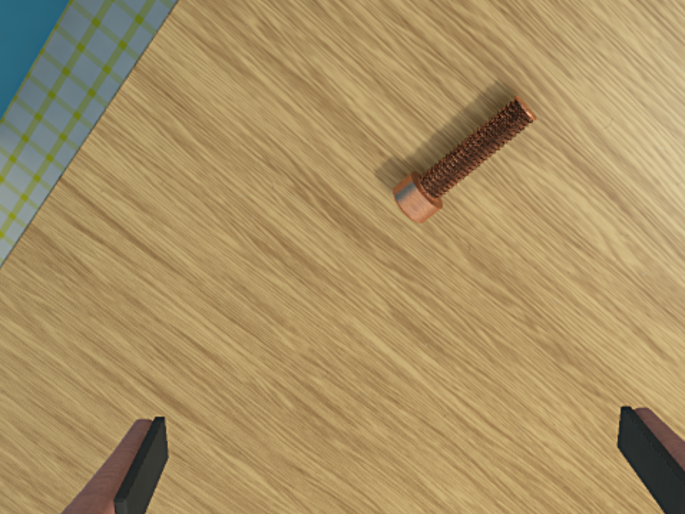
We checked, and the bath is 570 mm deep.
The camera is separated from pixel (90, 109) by 1140 mm.
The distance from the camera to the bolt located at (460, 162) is 409 mm.
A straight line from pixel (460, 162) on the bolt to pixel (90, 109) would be 913 mm long.
